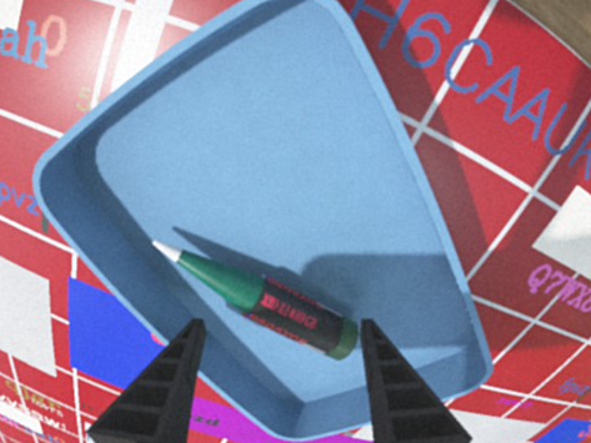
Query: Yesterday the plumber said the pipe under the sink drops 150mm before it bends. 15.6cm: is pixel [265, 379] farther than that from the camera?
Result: Yes.
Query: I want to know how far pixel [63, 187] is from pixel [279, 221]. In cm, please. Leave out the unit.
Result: 8.2
